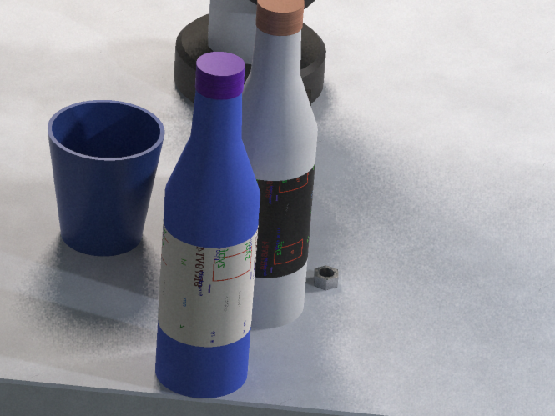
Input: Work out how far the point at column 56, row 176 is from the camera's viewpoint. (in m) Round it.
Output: 2.5m.
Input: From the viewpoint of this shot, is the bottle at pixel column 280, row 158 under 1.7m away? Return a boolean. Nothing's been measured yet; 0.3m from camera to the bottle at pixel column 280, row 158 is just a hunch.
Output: False.
